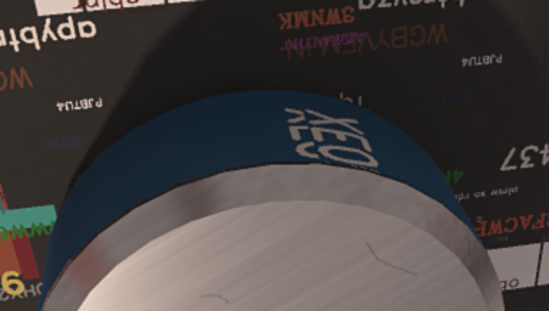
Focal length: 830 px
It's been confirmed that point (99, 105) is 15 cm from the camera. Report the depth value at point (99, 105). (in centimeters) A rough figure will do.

Relative to the camera, point (99, 105) sits at a depth of 15 cm.

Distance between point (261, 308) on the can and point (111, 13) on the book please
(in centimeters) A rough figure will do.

The distance from point (261, 308) on the can to point (111, 13) on the book is 5 cm.

